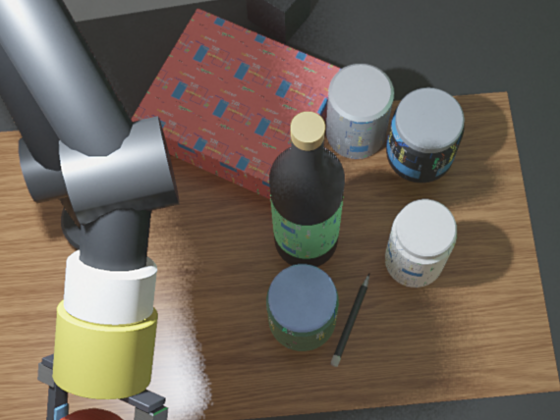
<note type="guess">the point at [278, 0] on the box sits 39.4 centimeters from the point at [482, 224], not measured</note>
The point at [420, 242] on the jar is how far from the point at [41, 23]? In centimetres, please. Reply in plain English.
A string stretched from the point at [420, 242] on the jar to the point at [41, 23] would measure 48.8 centimeters.
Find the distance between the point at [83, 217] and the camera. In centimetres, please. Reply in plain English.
The z-distance from the camera to the point at [83, 217] is 65.3 centimeters.
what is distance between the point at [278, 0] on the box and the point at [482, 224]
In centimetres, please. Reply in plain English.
A straight line from the point at [278, 0] on the box to the point at [482, 224] would be 36.8 centimeters long.
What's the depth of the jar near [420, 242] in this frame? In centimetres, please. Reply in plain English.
Seen from the camera, the jar near [420, 242] lies at a depth of 95.1 centimeters.
